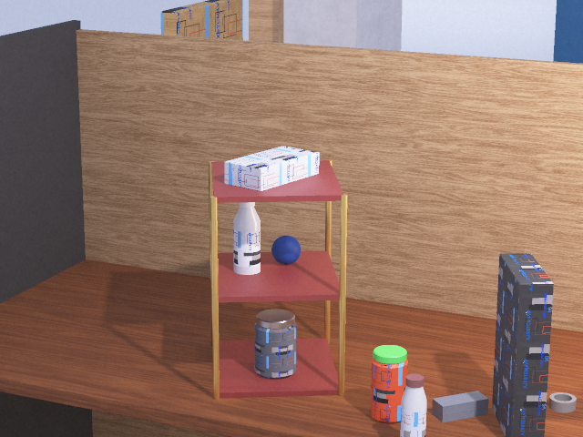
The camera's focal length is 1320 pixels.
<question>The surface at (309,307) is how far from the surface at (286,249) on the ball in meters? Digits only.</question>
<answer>0.41</answer>
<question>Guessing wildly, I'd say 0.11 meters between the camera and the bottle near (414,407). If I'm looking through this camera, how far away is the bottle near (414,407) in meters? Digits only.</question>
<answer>2.19</answer>
